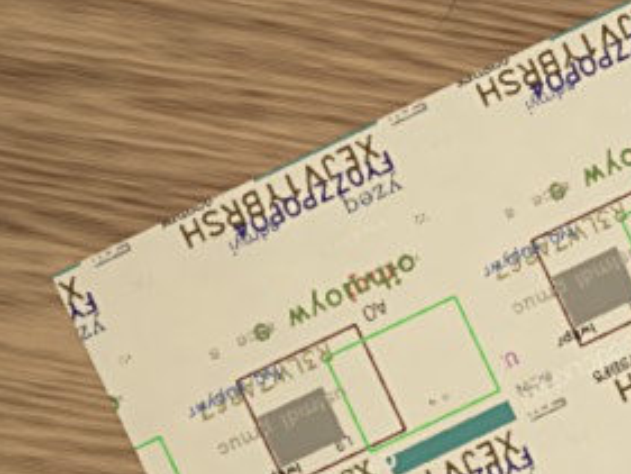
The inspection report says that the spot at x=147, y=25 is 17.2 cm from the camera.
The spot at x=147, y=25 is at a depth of 17.2 cm.
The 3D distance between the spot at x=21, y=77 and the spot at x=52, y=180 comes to 2.1 cm.
